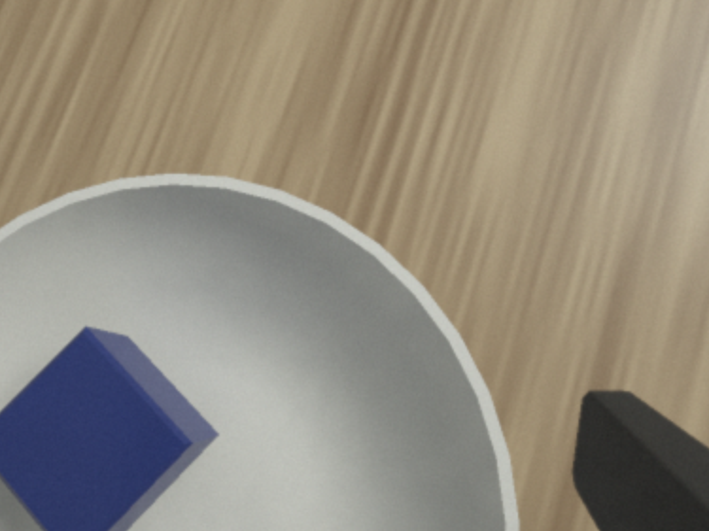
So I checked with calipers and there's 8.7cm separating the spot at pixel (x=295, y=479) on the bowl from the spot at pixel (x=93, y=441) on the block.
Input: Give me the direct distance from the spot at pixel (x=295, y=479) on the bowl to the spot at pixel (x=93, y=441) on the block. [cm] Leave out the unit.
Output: 8.7
